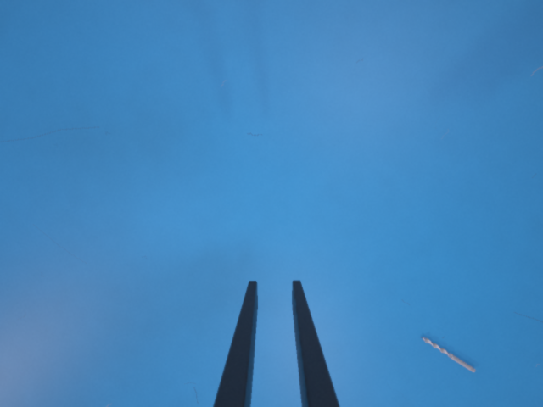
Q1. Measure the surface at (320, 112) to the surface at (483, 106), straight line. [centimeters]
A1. 9.5

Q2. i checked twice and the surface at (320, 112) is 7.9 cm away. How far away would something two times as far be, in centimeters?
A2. 15.8

